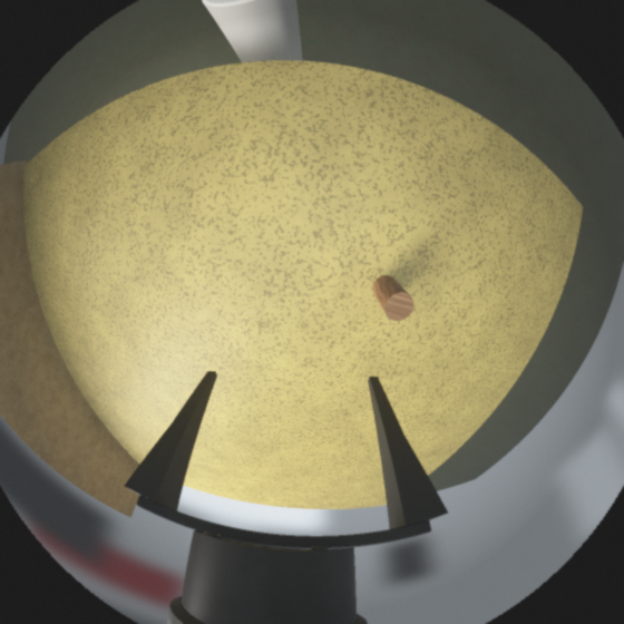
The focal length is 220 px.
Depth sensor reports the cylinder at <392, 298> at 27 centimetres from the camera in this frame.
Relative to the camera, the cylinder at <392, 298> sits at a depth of 27 centimetres.
